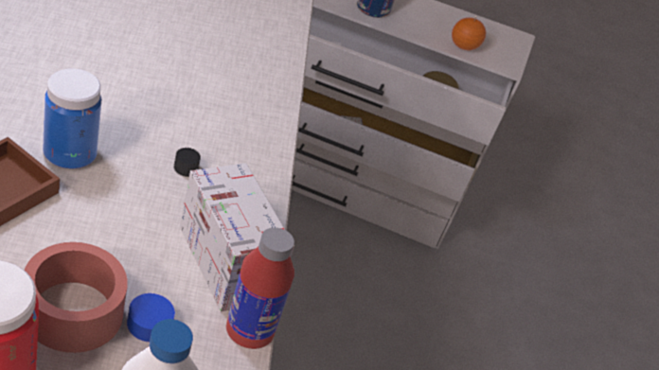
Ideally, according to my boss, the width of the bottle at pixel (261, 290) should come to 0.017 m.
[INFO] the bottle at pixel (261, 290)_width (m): 0.048
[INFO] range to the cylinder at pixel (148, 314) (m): 0.899
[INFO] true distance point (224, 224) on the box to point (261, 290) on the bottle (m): 0.089
